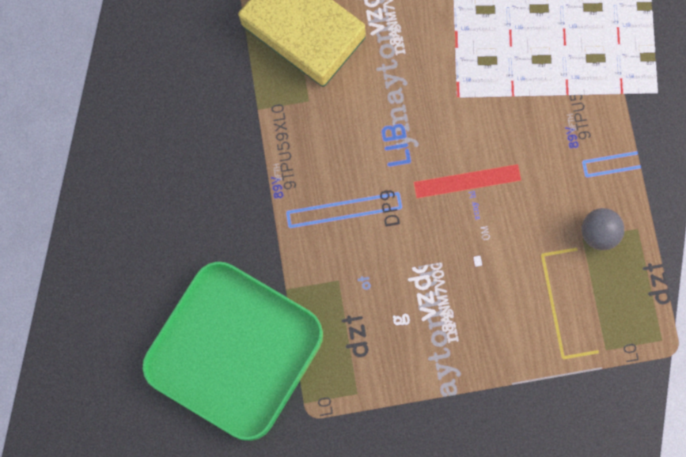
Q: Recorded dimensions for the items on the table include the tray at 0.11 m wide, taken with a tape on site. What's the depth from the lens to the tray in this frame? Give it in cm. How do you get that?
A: True span ≈ 11.0 cm (your figure)
Edges: (172, 313), (294, 387)
Span in pixels = √((294 - 172)² + (387 - 313)²) = 143 px
Focal length ≈ 1410 px
Depth = focal length × true span / span in pixels = 1410 × 11.0 / 143 = 108.5 cm
